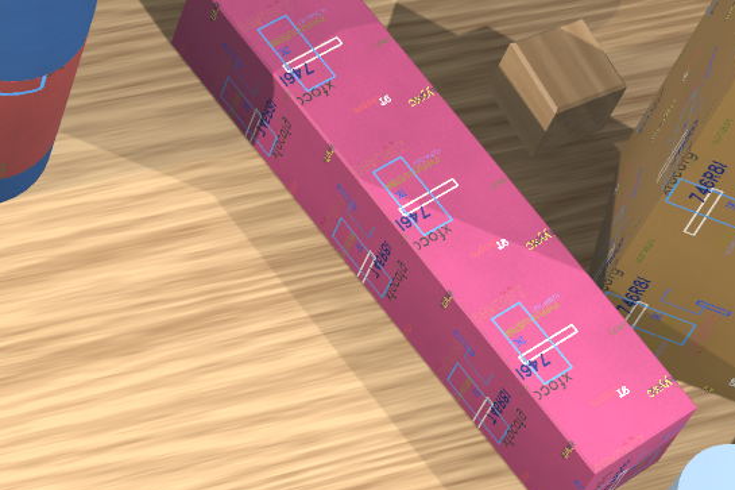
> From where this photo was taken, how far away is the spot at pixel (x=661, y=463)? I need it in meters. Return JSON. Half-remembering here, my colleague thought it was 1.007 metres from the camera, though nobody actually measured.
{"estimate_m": 0.957}
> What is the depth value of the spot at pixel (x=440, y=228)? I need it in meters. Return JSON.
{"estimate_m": 0.934}
